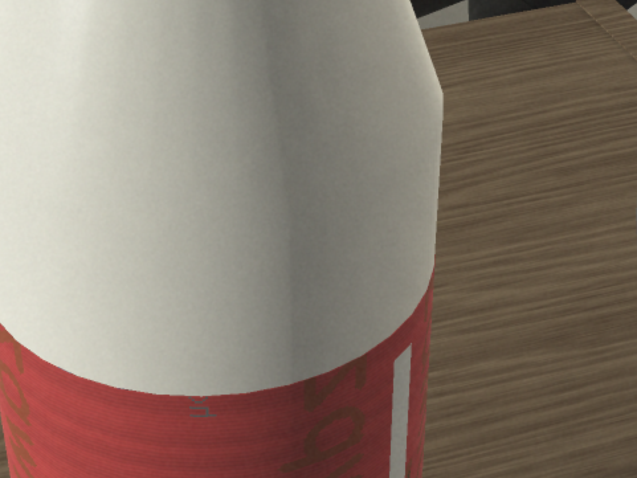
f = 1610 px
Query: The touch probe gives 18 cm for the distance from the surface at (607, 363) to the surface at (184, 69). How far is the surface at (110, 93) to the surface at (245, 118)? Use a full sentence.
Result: Taking depth into account, the surface at (110, 93) and the surface at (245, 118) are 1.2 cm apart.
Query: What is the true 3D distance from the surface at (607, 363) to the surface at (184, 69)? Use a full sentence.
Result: Measured point to point, the surface at (607, 363) and the surface at (184, 69) are 18 cm apart.
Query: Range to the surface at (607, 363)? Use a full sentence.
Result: Measured from the camera, the surface at (607, 363) is 30.1 cm away.
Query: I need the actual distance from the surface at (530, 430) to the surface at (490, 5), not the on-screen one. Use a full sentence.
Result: The distance from the surface at (530, 430) to the surface at (490, 5) is 23.2 cm.
